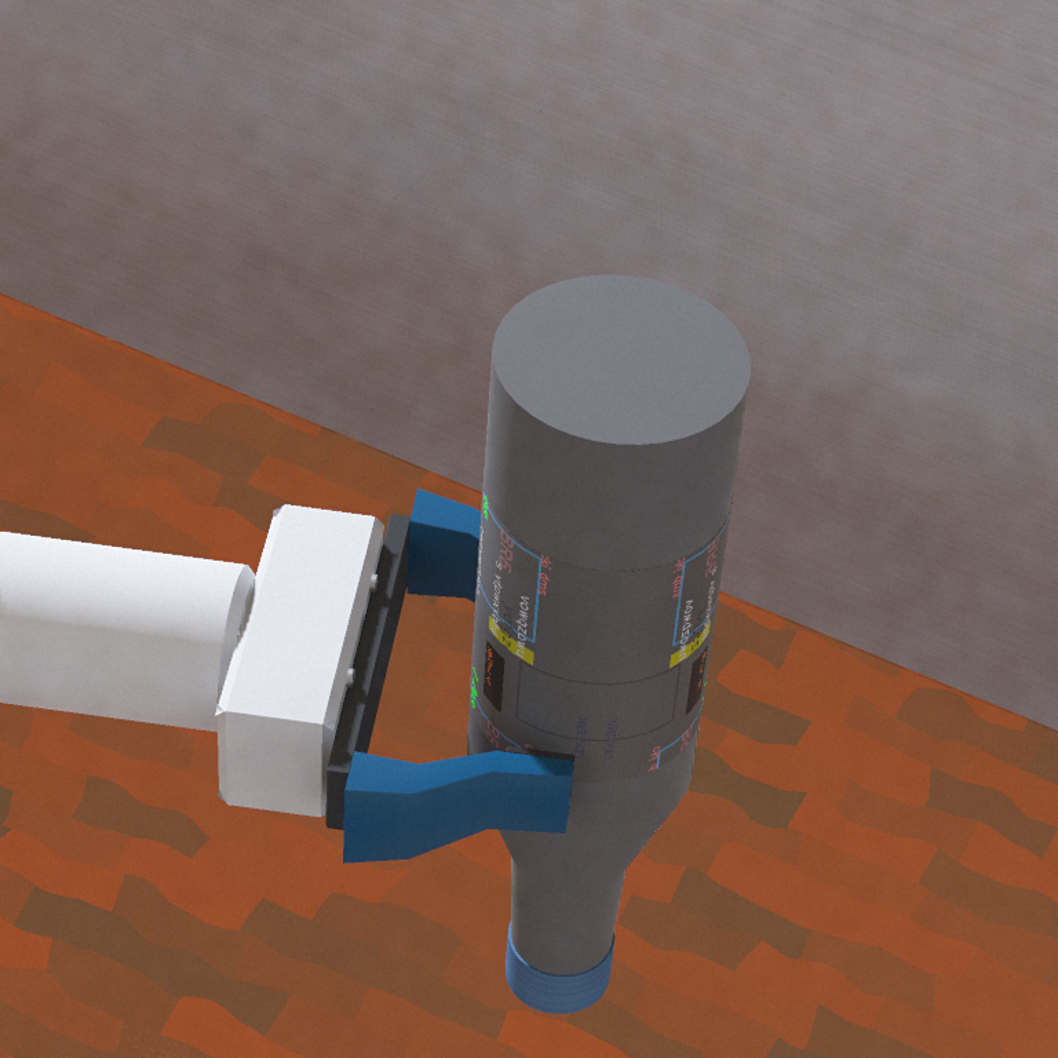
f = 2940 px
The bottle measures 2.3 inches across.
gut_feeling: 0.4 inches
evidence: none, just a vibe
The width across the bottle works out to 2.3 inches.
